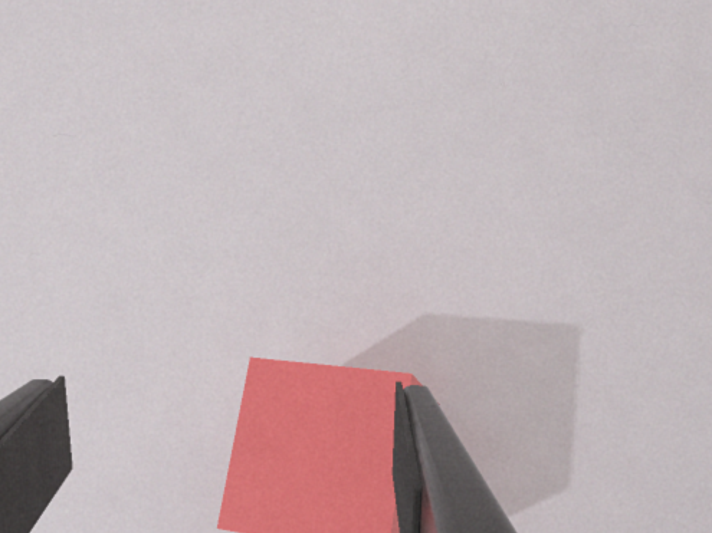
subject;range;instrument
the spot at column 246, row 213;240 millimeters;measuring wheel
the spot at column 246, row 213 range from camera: 240 millimeters
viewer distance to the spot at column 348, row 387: 171 millimeters
